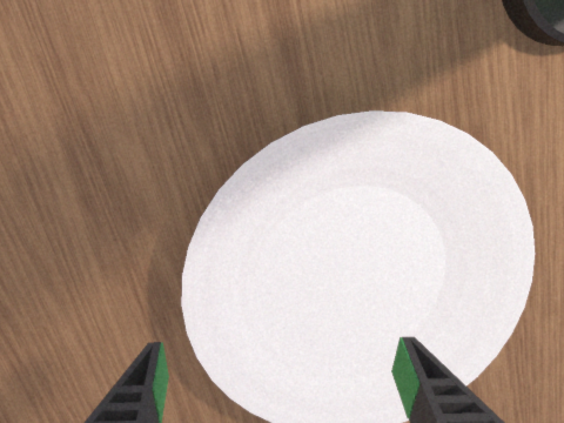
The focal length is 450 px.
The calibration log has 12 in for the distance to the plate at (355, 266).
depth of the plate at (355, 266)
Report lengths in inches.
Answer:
12 in.
